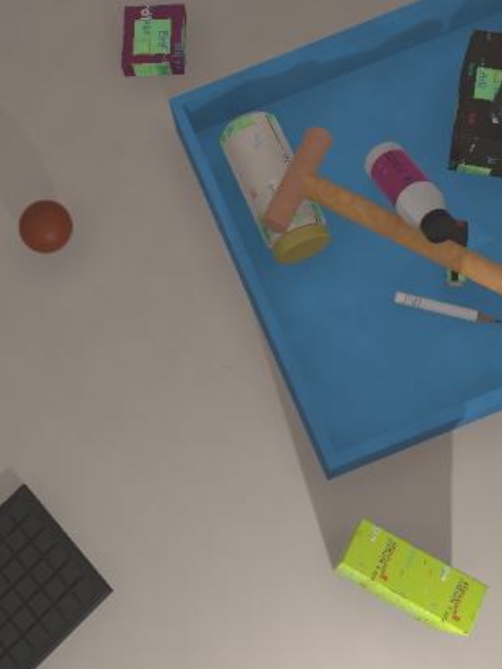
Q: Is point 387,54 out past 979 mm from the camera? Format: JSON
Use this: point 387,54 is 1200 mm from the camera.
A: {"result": true}
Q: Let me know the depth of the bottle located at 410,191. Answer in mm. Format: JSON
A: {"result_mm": 1038}
